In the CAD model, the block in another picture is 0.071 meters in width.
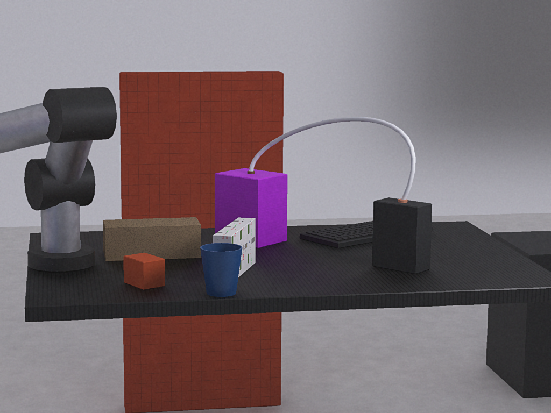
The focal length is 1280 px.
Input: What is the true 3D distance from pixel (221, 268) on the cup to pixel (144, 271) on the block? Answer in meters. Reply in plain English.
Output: I get 0.16 meters.
